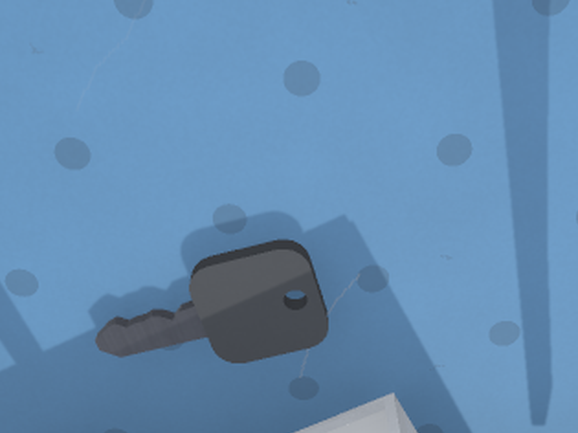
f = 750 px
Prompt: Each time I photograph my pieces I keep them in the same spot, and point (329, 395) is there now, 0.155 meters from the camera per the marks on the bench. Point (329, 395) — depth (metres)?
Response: 0.155

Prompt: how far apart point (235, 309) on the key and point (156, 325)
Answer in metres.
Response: 0.016

